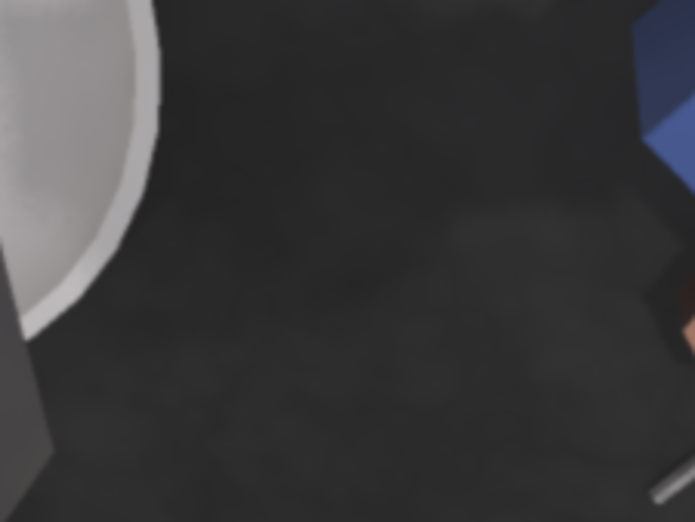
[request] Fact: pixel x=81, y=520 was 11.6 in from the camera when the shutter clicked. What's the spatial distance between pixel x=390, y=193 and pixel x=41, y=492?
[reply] 4.4 in
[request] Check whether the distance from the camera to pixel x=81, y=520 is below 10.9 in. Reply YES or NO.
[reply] NO
